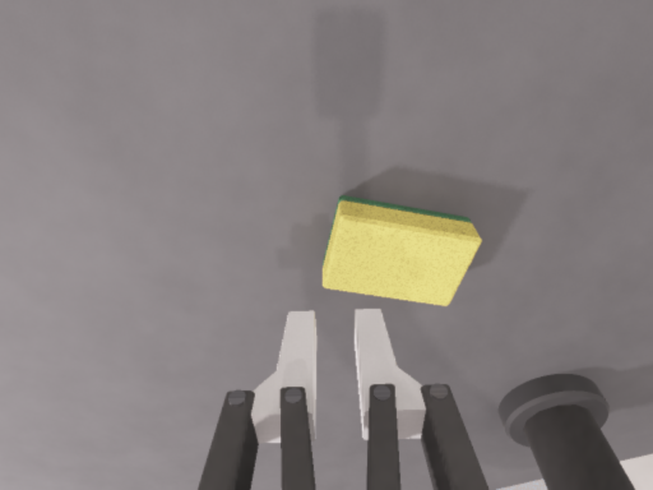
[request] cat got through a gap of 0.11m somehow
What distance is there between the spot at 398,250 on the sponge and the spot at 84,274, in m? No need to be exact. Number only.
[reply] 0.22
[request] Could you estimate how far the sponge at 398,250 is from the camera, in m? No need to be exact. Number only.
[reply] 0.24
